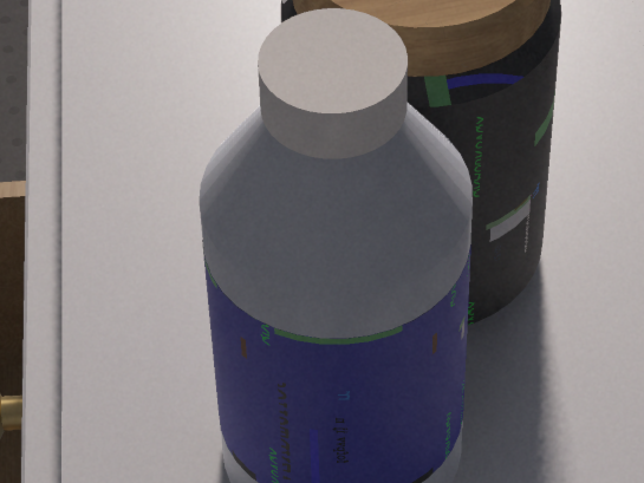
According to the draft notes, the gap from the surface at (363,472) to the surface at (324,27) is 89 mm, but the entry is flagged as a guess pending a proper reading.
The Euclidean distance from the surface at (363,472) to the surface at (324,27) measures 109 mm.
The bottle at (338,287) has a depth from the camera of 457 mm.
